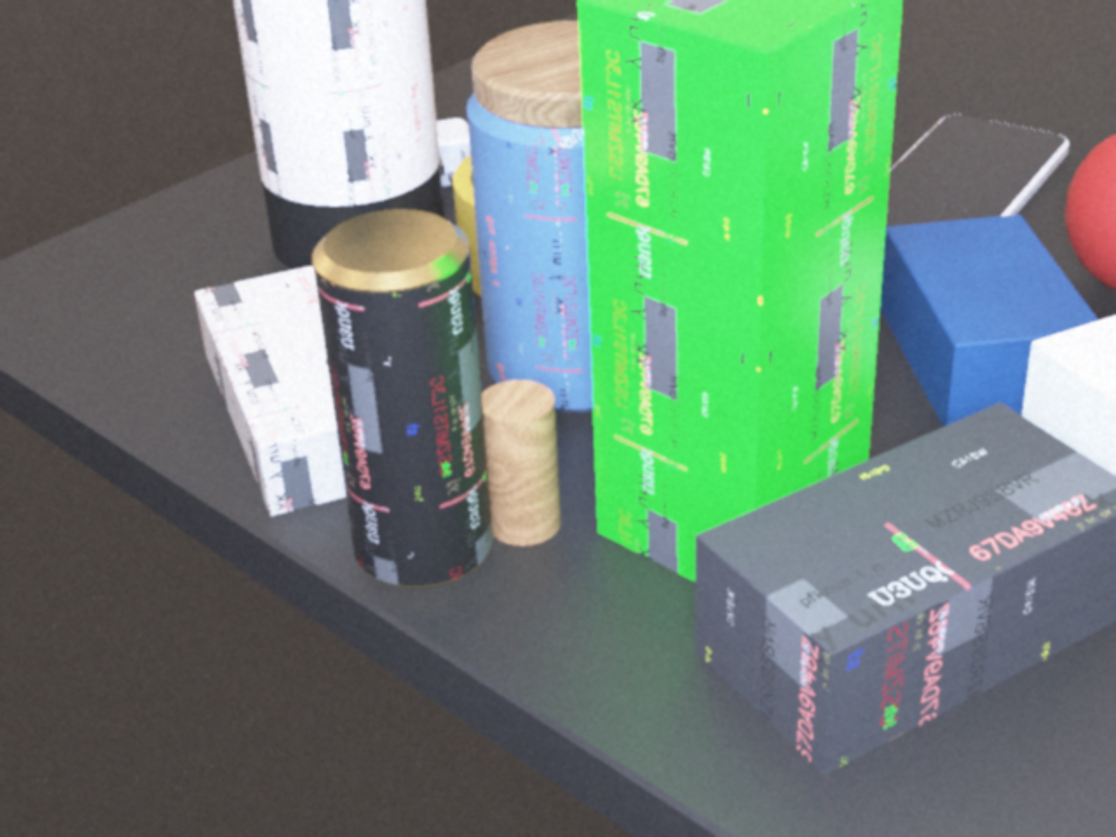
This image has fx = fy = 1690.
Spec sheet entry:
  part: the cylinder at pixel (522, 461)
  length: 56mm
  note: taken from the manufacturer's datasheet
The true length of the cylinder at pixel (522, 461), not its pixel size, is 56mm.
